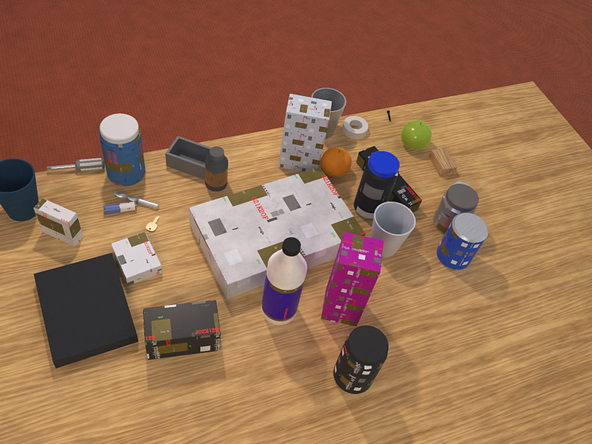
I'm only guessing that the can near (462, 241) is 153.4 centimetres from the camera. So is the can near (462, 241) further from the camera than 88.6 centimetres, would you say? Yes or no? Yes
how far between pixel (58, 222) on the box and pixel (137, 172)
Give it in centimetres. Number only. 20.3
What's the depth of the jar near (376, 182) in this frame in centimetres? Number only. 122.3
